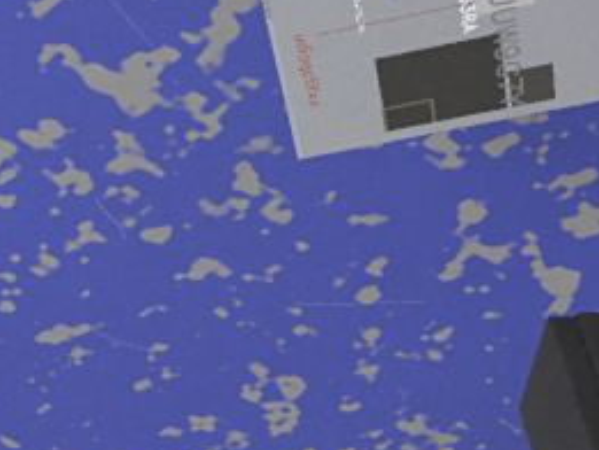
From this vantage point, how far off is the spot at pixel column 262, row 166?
308 mm
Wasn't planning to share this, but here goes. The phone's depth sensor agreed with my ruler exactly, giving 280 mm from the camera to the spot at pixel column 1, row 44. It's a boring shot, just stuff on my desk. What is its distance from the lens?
280 mm
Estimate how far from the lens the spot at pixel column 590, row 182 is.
327 mm
